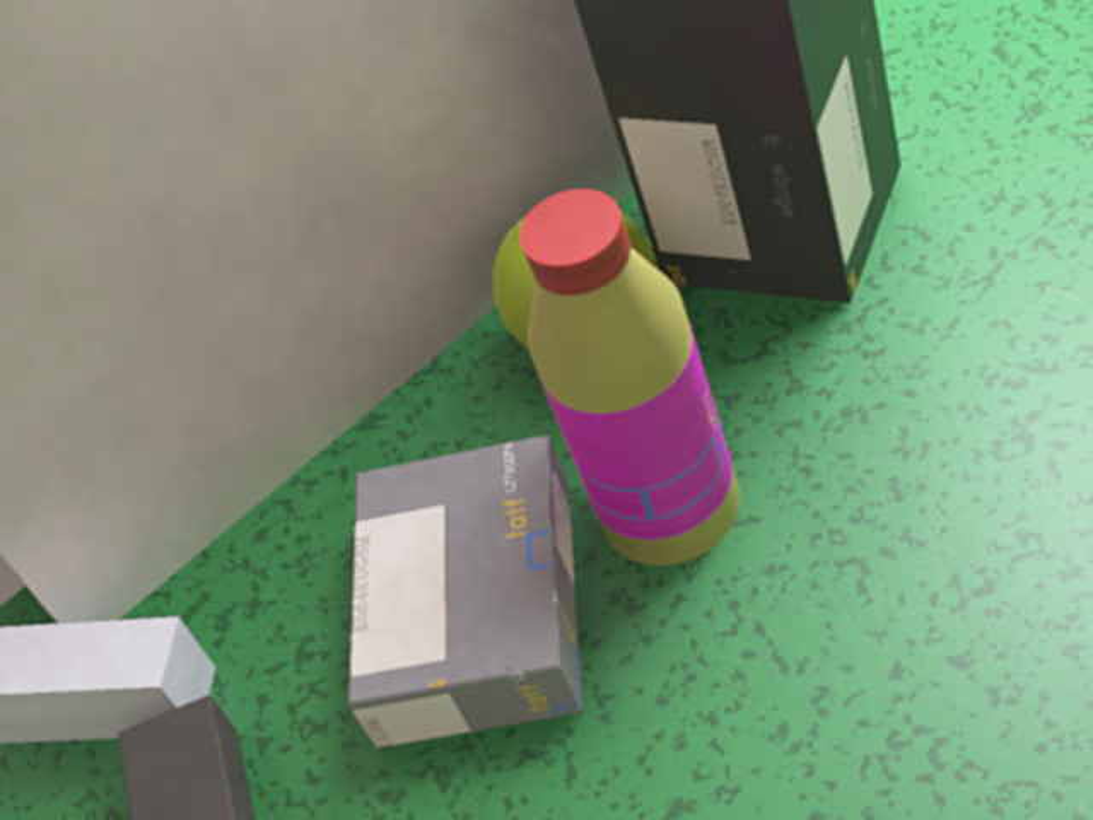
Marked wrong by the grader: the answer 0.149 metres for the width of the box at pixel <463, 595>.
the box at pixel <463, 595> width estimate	0.072 metres.
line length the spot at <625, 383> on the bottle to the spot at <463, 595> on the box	0.097 metres.
